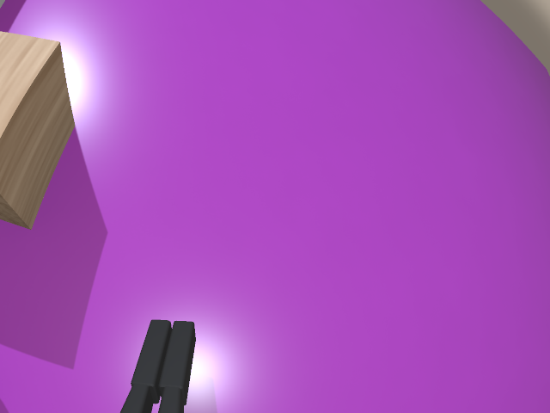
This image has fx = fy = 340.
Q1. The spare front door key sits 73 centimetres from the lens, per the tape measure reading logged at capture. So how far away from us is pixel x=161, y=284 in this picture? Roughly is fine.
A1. 13 centimetres.

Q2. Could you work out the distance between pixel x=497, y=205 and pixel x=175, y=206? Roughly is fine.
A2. 24 centimetres.

